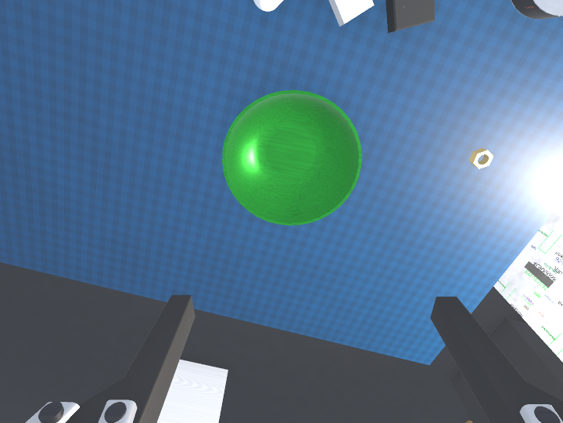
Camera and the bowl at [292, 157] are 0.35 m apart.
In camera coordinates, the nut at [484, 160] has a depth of 0.348 m.
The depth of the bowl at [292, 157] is 0.35 m.
